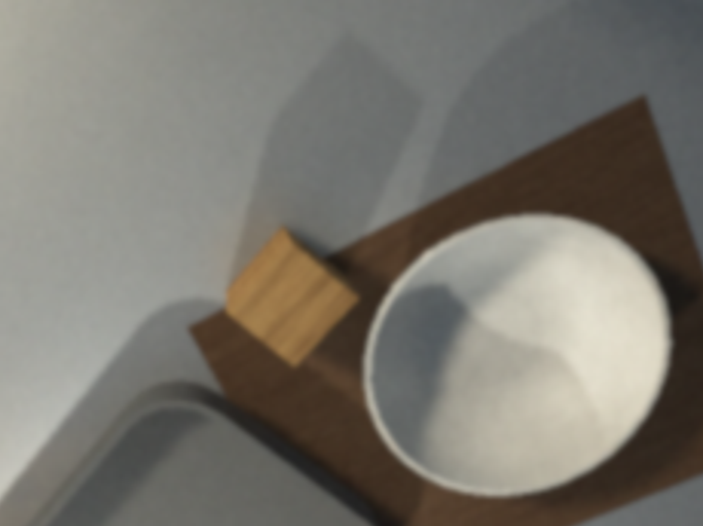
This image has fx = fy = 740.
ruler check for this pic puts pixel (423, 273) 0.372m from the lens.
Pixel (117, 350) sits 0.371m from the camera.
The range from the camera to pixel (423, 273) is 0.372m.
